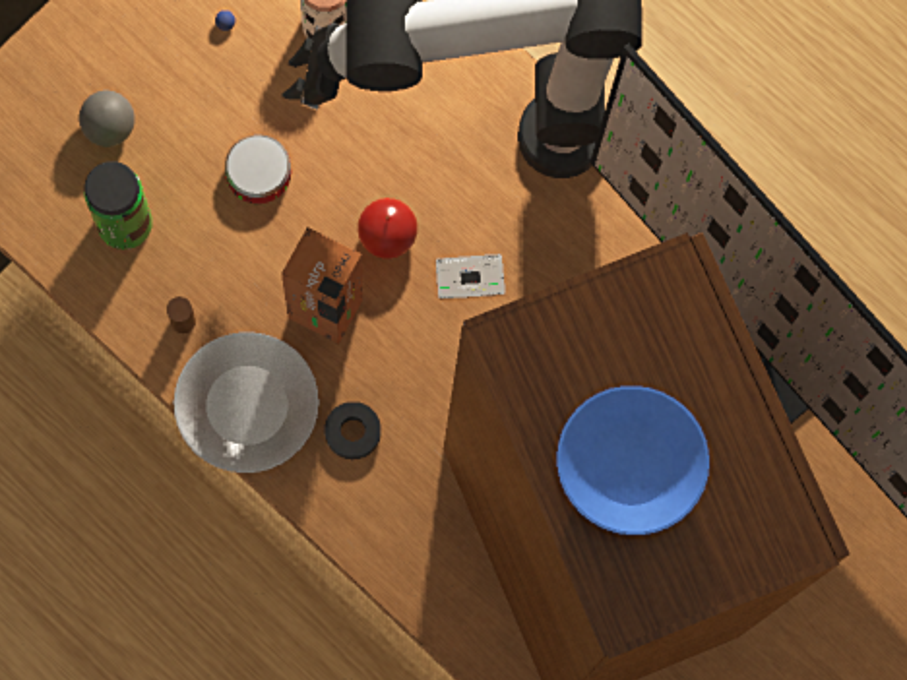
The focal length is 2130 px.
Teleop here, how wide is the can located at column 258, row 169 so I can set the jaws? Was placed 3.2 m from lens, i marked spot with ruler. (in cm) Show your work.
Distance = 320.0 cm (your figure)
Edges: (225, 169), (289, 169)
Apparent span = 289 - 225 = 64 px
Physical span = distance × apparent span / focal length = 320.0 × 64 / 2130 = 9.6 cm
